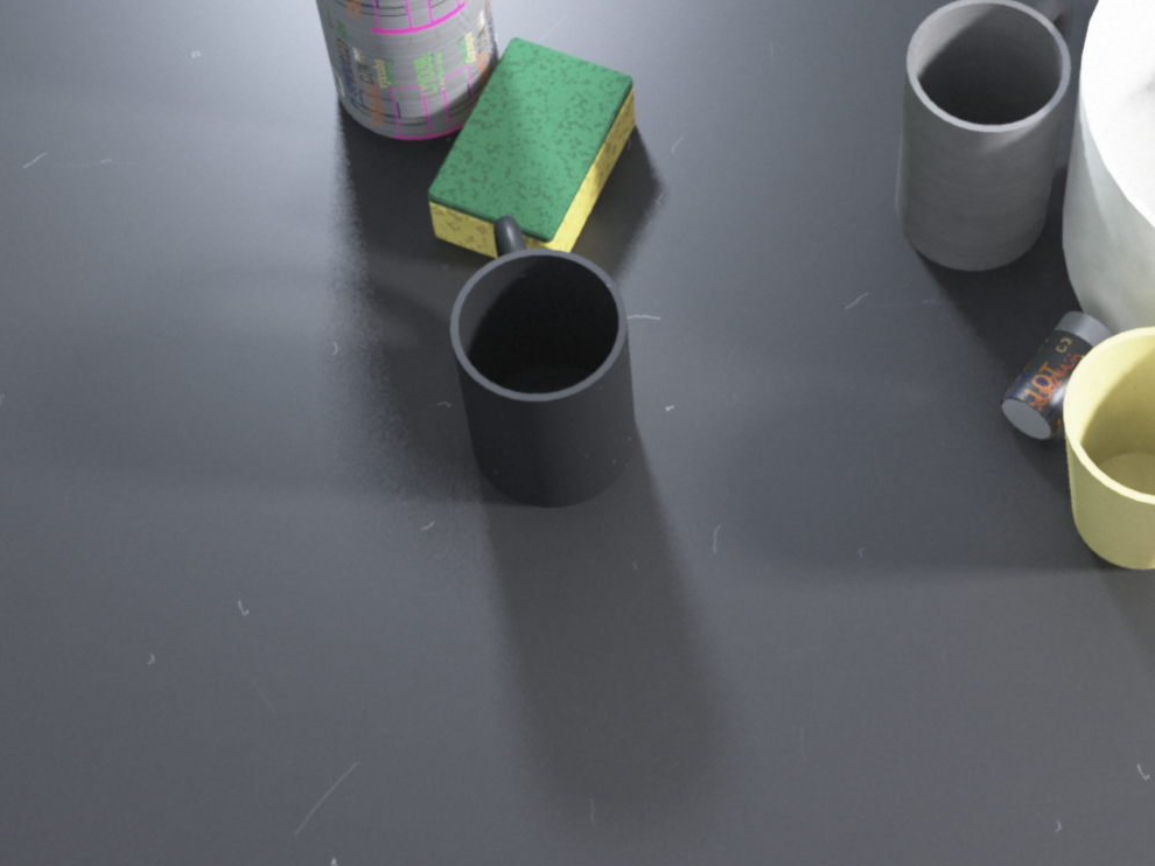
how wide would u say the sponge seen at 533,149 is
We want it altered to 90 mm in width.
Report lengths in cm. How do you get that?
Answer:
Depth ≈ 120.4 cm
Edges: (466, 121), (600, 190)
Apparent size = √((600 - 466)² + (190 - 121)²) = 151 px
Focal length ≈ 2830 px
Actual size = depth · apparent size / focal length = 120.4 · 151 / 2830 = 6.4 cm
